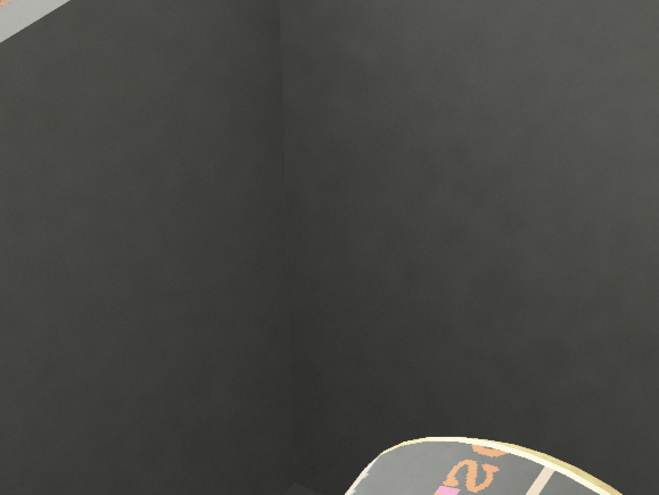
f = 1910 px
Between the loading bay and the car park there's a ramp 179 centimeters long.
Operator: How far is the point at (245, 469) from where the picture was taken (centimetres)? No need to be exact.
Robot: 46
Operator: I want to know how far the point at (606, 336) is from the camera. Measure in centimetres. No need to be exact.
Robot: 40
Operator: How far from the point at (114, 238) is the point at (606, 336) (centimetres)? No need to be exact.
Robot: 11
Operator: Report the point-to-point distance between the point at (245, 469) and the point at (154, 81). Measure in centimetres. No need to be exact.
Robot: 12
